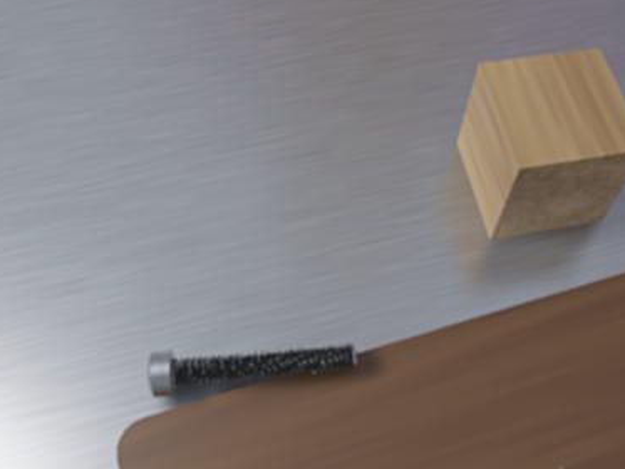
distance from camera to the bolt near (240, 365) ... 7.7 inches
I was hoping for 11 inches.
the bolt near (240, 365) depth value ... 7.7 inches
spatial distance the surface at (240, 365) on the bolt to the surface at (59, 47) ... 5.5 inches
